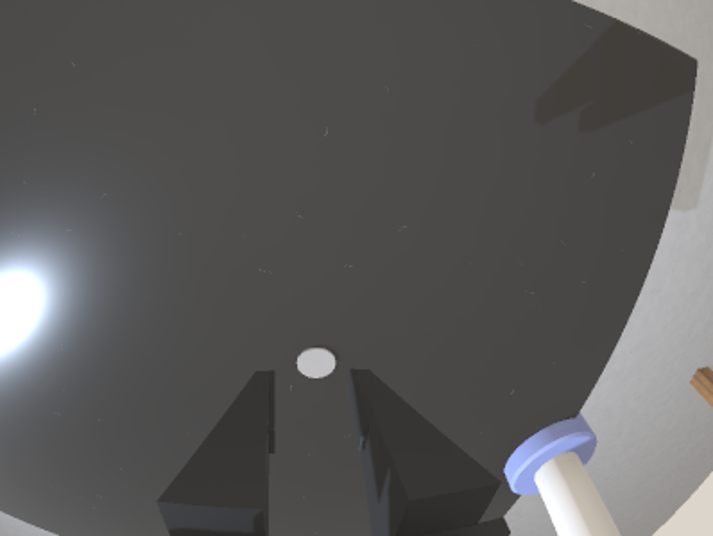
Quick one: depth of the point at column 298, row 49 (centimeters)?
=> ~17.5 cm
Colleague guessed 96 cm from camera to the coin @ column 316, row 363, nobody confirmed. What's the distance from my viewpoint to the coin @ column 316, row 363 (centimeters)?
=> ~25.6 cm
